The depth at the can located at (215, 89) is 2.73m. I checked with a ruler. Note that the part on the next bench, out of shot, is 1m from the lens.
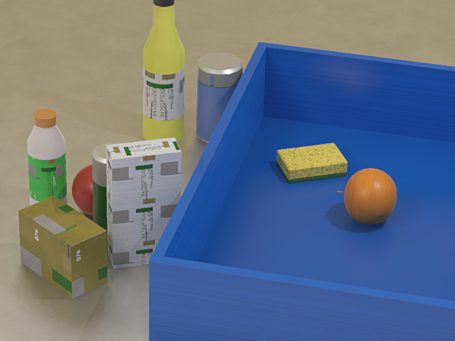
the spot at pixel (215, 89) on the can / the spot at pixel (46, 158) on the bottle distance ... 0.35m
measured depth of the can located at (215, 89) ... 2.73m
